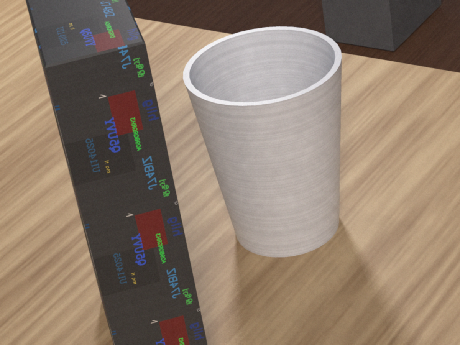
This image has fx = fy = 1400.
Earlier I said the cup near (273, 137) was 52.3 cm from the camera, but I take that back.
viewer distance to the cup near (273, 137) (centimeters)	64.2
